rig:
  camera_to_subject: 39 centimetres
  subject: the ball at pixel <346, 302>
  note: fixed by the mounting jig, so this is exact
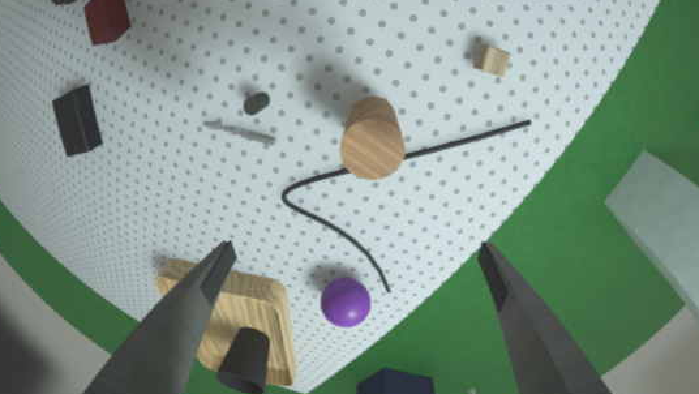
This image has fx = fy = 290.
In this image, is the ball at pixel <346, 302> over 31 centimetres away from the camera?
Yes
